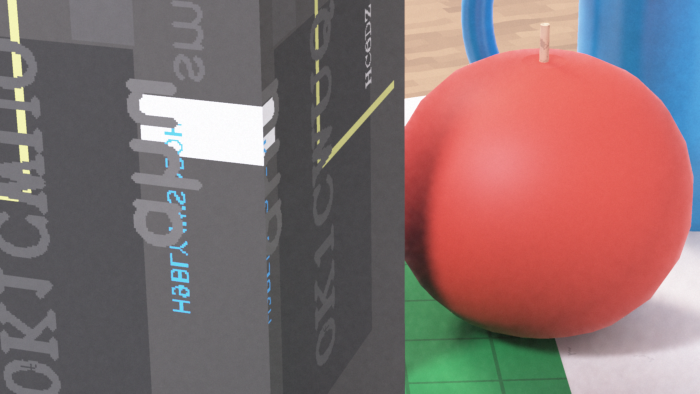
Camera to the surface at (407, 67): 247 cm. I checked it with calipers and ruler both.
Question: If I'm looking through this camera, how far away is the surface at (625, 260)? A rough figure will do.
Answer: 47 cm

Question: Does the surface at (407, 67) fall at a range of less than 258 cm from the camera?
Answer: yes

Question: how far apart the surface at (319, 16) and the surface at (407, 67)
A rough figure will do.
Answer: 220 cm

